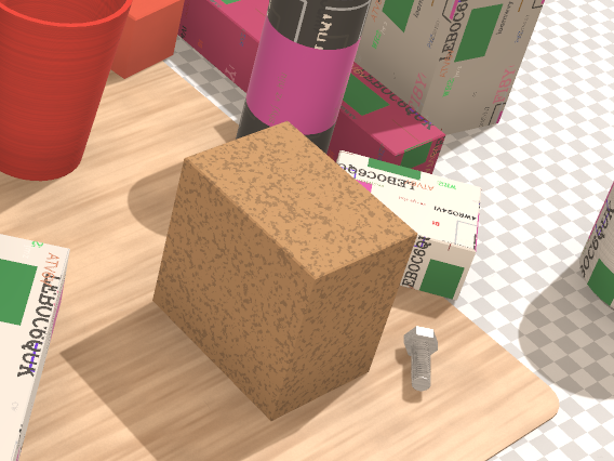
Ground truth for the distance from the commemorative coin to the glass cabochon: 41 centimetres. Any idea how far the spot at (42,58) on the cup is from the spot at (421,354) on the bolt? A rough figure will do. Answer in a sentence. It's about 24 centimetres.
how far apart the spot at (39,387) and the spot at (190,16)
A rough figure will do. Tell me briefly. Just about 32 centimetres.
